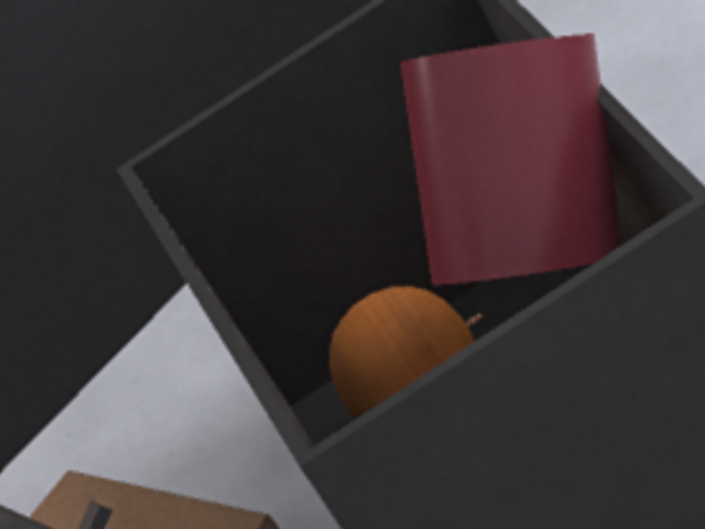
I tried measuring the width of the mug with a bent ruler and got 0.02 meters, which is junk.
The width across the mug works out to 0.08 meters.
